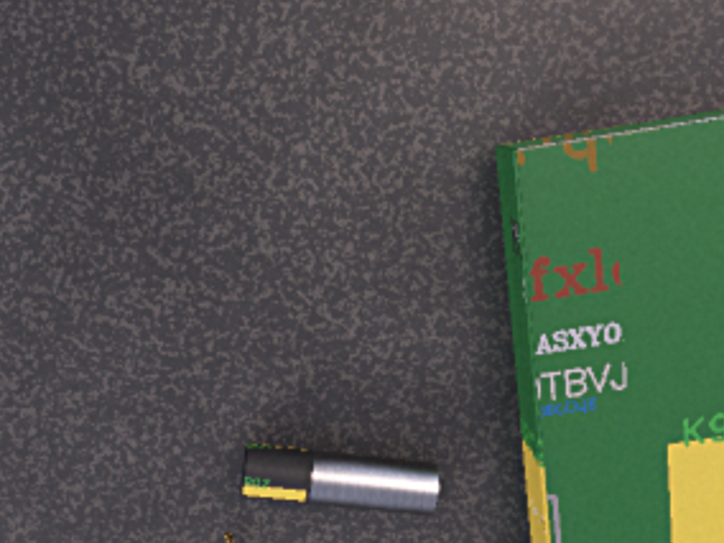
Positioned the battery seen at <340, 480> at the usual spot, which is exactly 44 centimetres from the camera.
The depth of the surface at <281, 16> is 42.2 centimetres.
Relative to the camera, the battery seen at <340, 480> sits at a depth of 44 centimetres.
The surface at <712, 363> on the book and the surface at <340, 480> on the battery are 16.5 centimetres apart.
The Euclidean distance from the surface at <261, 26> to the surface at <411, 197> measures 9.6 centimetres.
